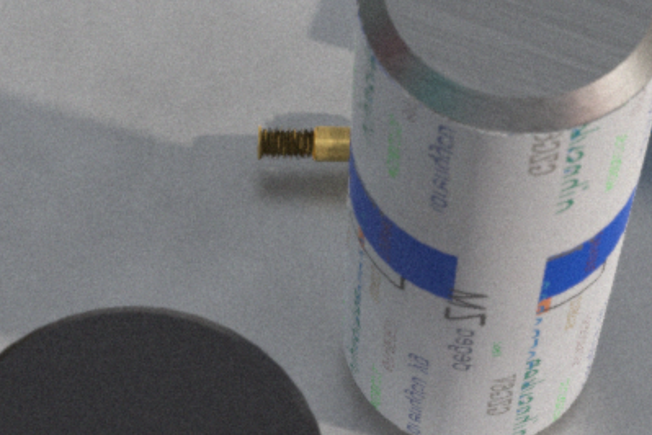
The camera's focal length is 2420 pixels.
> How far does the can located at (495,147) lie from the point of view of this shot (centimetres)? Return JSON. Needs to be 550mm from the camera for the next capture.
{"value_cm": 39.6}
